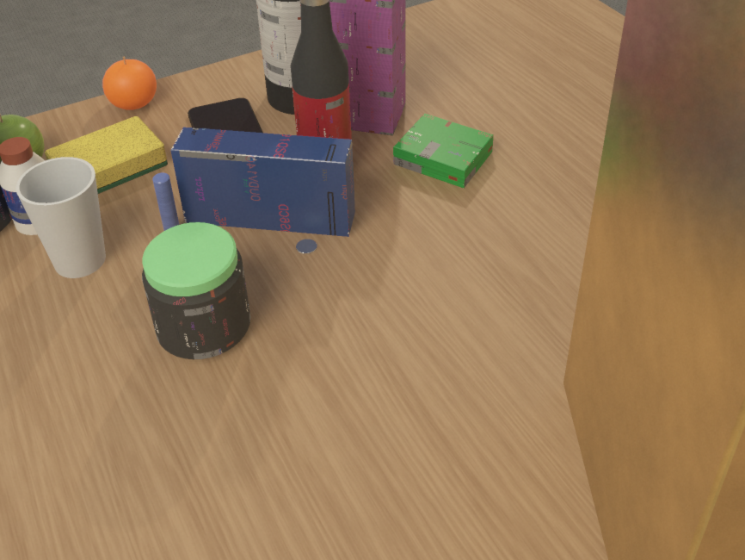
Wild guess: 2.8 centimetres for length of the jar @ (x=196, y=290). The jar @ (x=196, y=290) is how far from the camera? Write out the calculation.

Actual span ≈ 11.8 cm
Opposite edges: (181, 225), (213, 355)
Span in the image = √((213 - 181)² + (355 - 225)²) = 134 px
Focal length ≈ 900 px
Depth = focal length · actual span / span in the image = 900 · 11.8 / 134 = 79.3 cm
